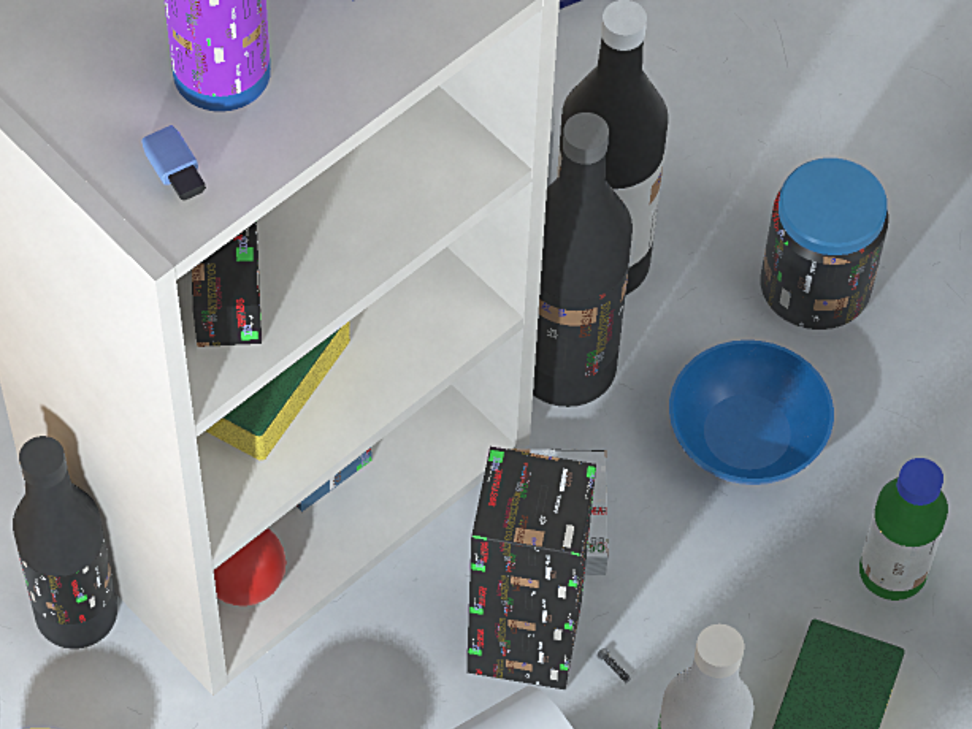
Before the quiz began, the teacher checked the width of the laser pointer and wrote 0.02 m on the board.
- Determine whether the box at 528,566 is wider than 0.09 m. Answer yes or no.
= no
